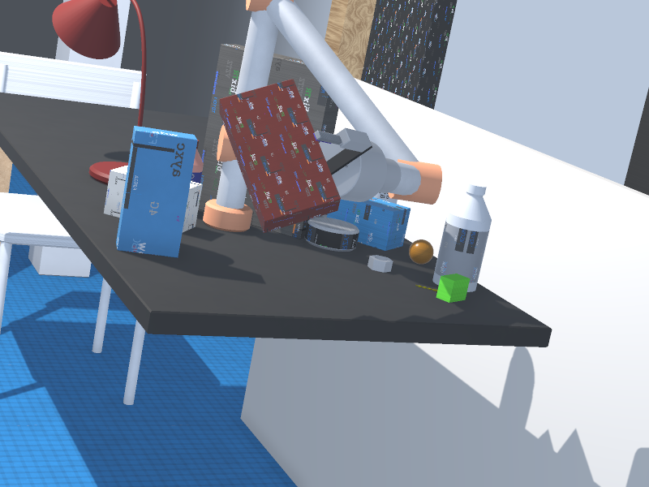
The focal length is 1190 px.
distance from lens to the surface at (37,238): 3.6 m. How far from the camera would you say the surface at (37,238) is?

3.6 m

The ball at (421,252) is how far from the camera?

2.28 m

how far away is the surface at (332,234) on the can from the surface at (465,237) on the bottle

0.27 m

